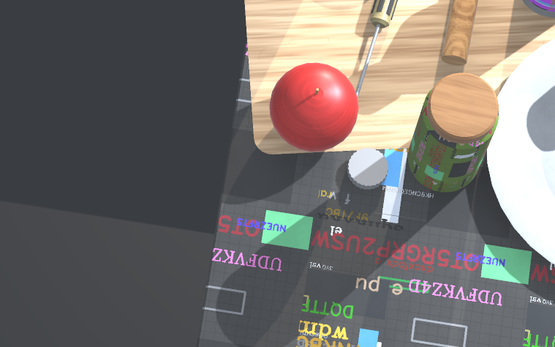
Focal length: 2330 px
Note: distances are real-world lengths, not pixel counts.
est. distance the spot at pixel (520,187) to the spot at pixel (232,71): 0.87 m
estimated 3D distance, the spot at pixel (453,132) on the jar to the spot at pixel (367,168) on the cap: 0.16 m
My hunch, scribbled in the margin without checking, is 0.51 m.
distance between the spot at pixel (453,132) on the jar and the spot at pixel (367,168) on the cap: 0.16 m
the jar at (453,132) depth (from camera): 2.07 m
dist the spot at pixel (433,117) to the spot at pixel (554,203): 0.2 m
